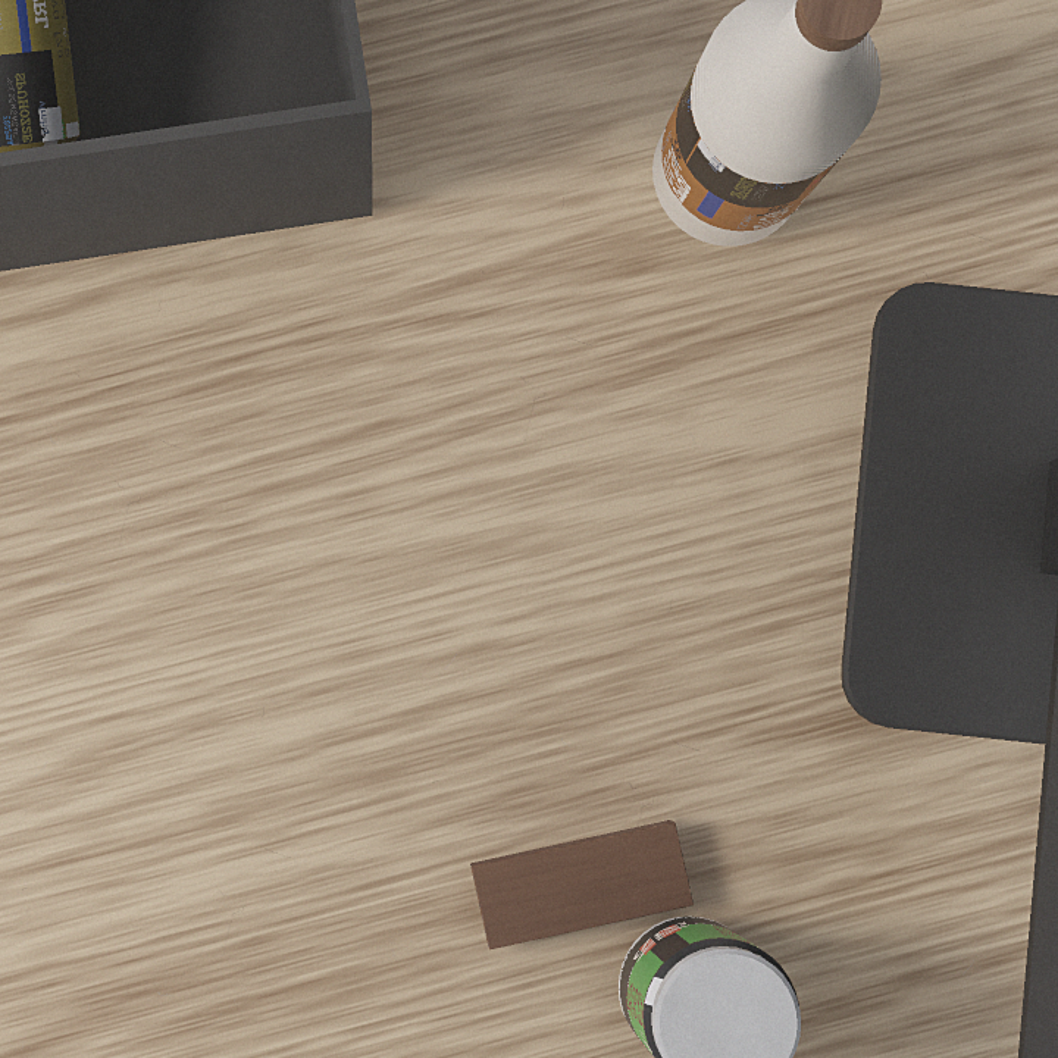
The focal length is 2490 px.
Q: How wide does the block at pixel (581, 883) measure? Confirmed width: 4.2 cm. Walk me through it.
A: True span = 4.2 cm (as stated)
There's nothing to calculate: the width is 4.2 cm.
